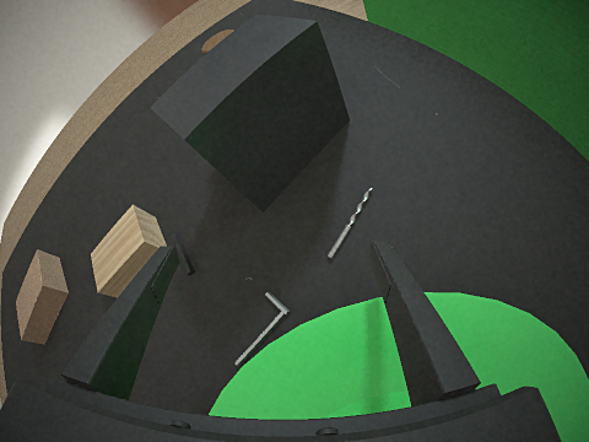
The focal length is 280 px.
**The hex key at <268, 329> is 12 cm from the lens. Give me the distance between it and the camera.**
12 cm.

